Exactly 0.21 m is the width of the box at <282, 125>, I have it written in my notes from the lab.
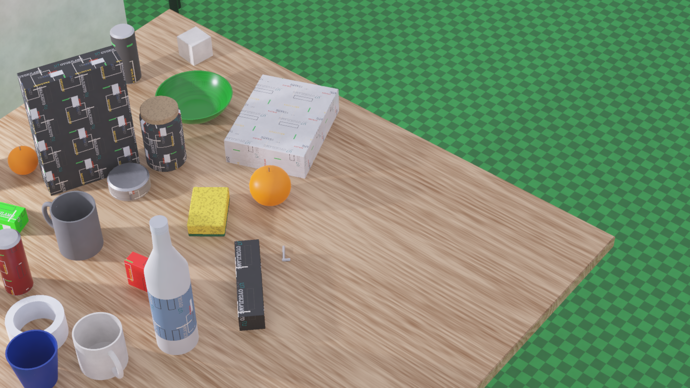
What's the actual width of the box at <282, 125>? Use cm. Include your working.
Physical span ~ 21.0 cm (your figure)
Answer: 21.0 cm
